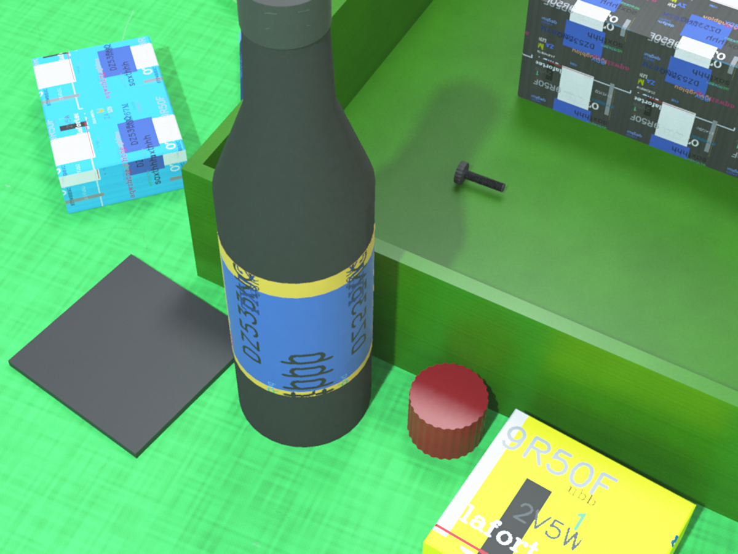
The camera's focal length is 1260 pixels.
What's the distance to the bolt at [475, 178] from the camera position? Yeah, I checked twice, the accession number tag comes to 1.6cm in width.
Its depth is about 64.1cm.
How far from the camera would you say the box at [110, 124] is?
Close to 63.8cm.
